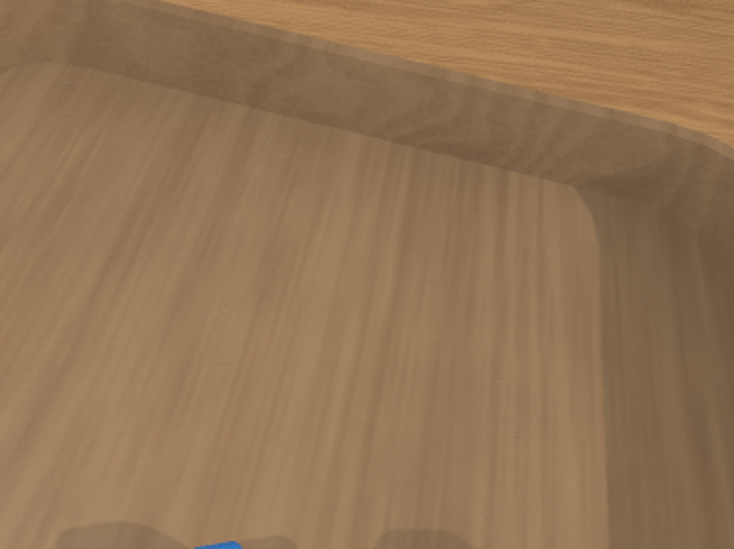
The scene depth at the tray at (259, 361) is 24.5 cm.
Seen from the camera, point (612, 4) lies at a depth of 40.1 cm.
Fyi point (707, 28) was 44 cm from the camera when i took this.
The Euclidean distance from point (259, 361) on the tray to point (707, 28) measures 29.7 cm.
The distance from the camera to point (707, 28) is 44 cm.
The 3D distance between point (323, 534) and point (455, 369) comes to 6.7 cm.
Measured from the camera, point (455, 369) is 28 cm away.
